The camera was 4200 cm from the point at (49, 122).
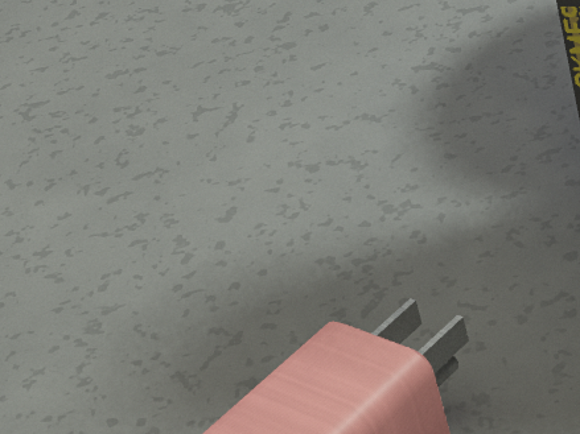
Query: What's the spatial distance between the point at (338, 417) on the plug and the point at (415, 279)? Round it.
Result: 8 cm
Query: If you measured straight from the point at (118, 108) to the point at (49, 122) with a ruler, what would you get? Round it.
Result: 2 cm
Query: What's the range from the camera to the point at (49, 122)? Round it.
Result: It looks closer to 57 cm, so I'd double-check that 4200 cm.
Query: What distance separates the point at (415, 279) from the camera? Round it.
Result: 47 cm
